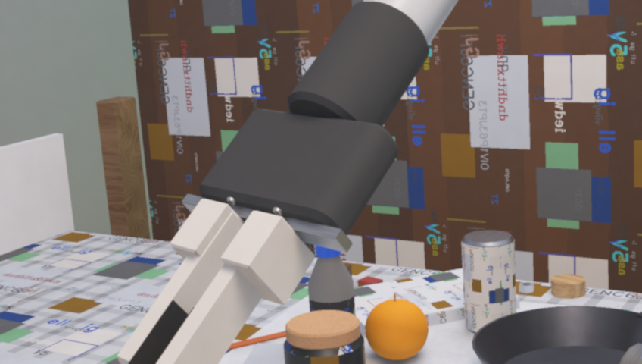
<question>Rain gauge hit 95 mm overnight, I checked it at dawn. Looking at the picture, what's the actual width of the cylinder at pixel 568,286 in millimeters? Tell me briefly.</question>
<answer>Edge to edge, the cylinder at pixel 568,286 spans 45 mm.</answer>
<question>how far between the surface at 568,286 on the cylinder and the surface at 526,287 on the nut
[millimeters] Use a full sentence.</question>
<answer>Measured in 3D, the distance from the surface at 568,286 on the cylinder to the surface at 526,287 on the nut is 62 mm.</answer>
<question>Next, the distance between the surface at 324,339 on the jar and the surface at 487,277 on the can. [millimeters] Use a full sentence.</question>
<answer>The Euclidean distance from the surface at 324,339 on the jar to the surface at 487,277 on the can measures 396 mm.</answer>
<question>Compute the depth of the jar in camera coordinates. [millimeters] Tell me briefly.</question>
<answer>The jar is at a depth of 968 mm.</answer>
